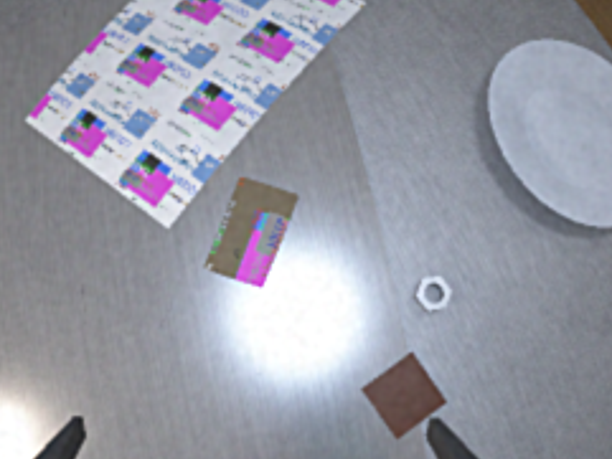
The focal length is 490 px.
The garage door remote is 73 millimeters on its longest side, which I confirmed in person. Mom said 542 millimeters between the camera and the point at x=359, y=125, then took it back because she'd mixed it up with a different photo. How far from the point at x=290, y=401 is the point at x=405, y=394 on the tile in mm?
Approximately 92 millimeters.
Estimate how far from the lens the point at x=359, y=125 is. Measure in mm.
431 millimeters.
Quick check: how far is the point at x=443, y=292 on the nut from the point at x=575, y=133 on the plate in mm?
My estimate is 215 millimeters.
